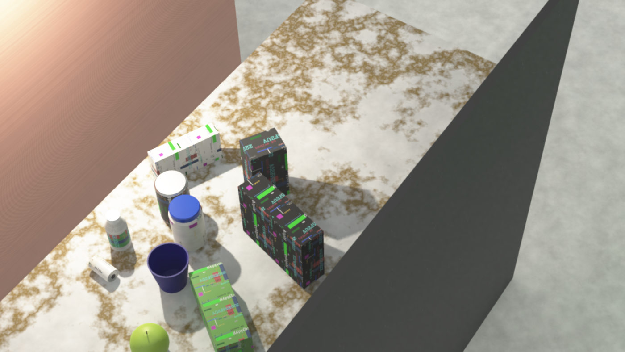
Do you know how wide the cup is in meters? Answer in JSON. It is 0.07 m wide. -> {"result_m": 0.07}
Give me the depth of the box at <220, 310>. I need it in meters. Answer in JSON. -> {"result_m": 1.69}
